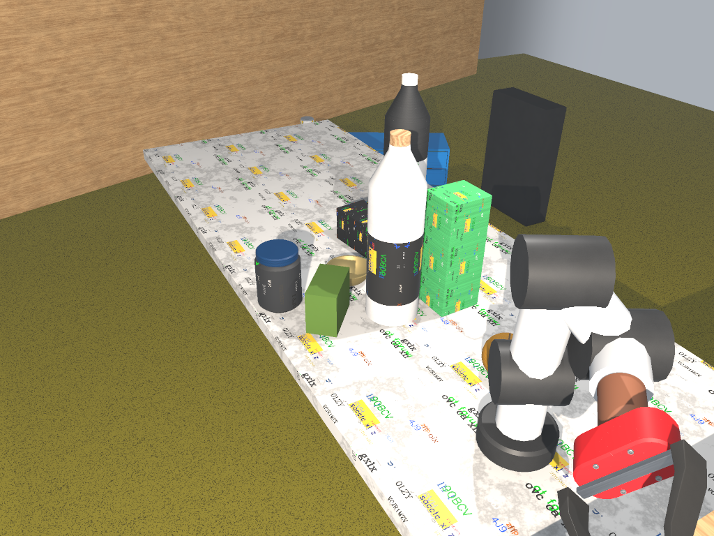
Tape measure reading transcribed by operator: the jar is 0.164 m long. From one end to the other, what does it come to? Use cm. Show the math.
True span = 16.4 cm, as given
So the length is 16.4 cm.
